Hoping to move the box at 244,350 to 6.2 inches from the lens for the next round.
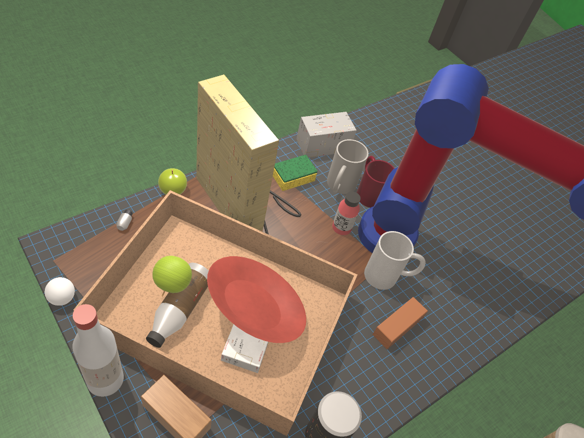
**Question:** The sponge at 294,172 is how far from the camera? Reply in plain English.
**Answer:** 47.3 inches or so.

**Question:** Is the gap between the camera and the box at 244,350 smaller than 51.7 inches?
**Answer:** Yes

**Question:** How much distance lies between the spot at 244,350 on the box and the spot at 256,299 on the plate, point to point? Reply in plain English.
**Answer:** Straight line: 3.9 inches.

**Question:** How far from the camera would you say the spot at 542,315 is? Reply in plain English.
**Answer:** Estimated at 43.9 inches.

